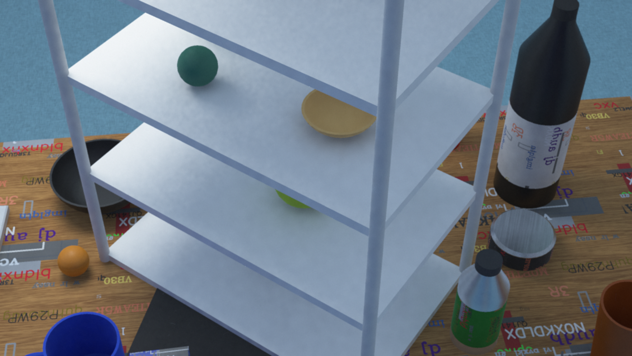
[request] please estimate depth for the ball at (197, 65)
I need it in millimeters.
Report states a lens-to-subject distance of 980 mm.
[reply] 980 millimeters
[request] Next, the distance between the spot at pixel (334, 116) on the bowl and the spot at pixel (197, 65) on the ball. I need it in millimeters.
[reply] approximately 148 millimeters
